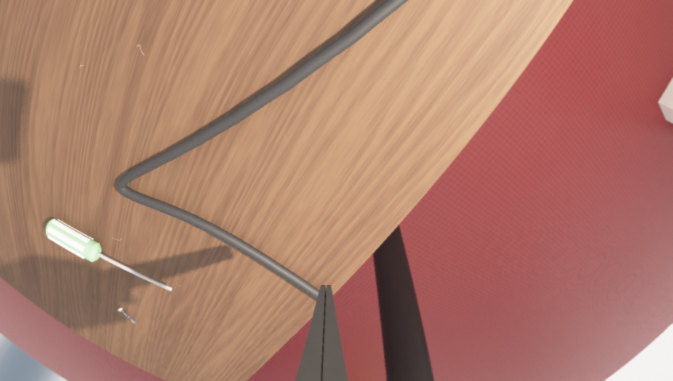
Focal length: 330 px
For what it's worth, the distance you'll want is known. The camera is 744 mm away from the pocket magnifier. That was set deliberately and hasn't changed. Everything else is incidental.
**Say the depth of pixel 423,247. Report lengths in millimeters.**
approx. 1381 mm

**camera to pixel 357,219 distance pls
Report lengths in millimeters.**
approx. 197 mm

